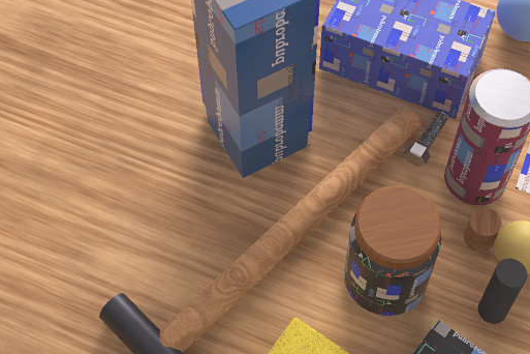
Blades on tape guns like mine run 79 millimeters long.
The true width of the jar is 65 millimeters.
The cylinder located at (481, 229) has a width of 24 millimeters.
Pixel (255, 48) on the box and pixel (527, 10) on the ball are 309 millimeters apart.
